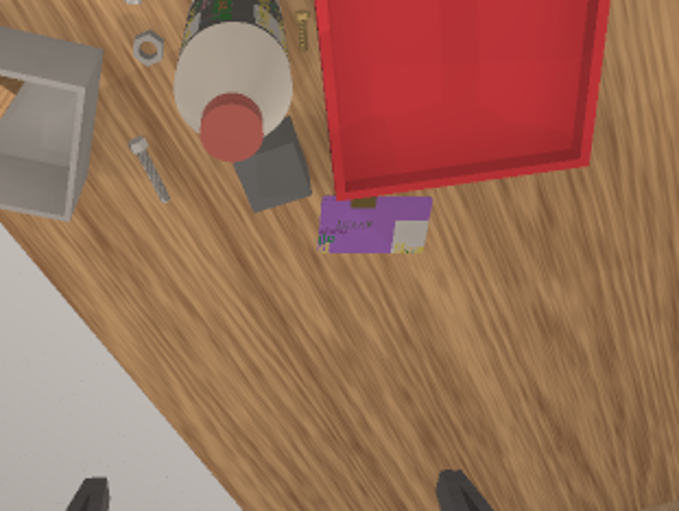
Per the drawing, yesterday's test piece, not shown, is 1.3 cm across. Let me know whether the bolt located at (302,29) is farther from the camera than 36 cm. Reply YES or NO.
YES.
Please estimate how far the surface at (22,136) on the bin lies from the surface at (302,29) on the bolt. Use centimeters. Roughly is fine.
Roughly 22 cm.
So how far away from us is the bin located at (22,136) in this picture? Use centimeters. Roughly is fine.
Roughly 48 cm.
